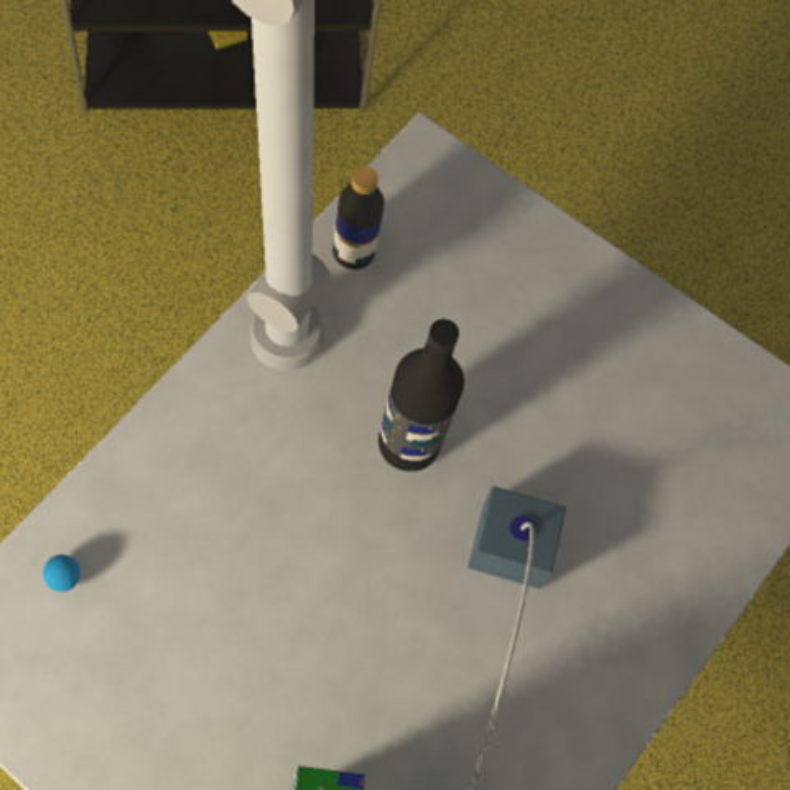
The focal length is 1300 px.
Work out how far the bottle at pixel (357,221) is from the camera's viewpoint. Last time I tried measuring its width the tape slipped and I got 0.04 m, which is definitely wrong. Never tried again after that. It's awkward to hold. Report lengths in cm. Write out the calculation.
Physical size: about 5.2 cm
Edges: (338, 214), (380, 221)
Size in the image = sqrt((380 - 338)^2 + (221 - 214)^2) = 43 px
Depth = focal length * physical size / size in the image = 1300 * 5.2 / 43 = 157.2 cm
